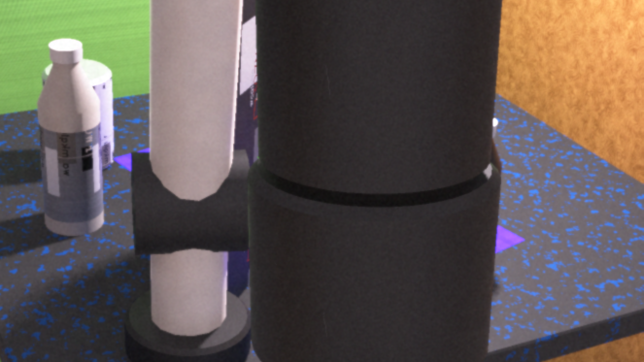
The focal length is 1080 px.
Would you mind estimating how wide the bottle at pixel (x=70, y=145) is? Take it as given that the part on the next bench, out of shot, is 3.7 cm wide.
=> I'd put it at 6 cm.
